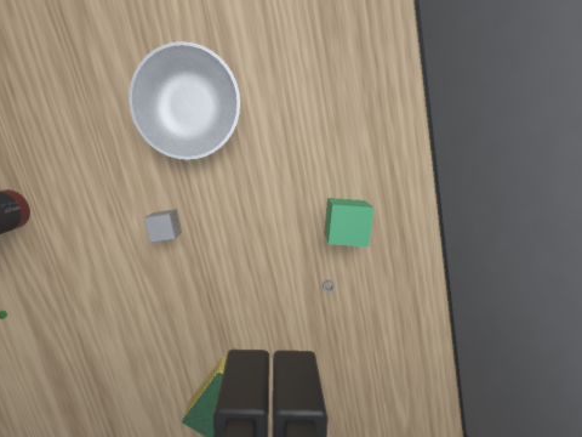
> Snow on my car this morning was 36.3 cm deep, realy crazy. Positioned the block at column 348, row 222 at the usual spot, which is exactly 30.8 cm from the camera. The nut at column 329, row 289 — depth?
about 35.7 cm
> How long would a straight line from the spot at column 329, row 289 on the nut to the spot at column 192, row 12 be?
about 28.5 cm
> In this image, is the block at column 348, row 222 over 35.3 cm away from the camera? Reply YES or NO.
NO
